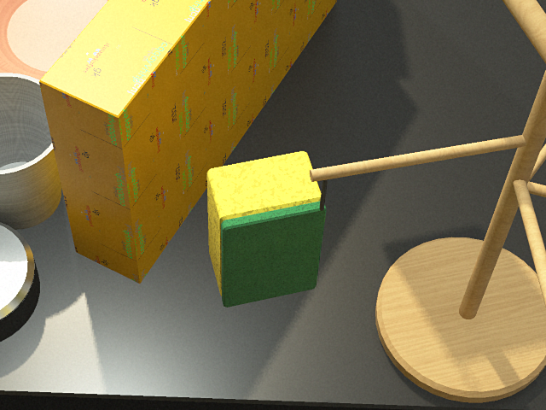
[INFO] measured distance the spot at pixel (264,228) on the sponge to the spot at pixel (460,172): 28 centimeters.
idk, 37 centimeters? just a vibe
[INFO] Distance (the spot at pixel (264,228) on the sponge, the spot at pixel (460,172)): 28 centimeters.
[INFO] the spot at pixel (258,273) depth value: 63 centimeters.
